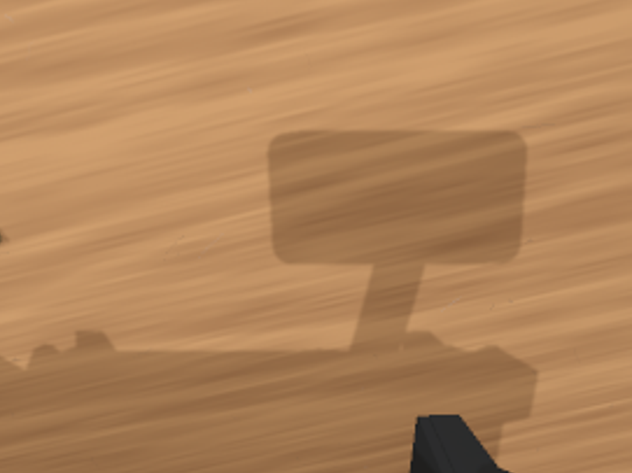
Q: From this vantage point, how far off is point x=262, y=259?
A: 0.206 meters from the camera.
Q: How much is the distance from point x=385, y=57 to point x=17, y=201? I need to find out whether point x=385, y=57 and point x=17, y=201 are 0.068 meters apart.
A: Close to 0.118 meters.
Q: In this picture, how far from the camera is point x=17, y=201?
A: Roughly 0.185 meters.
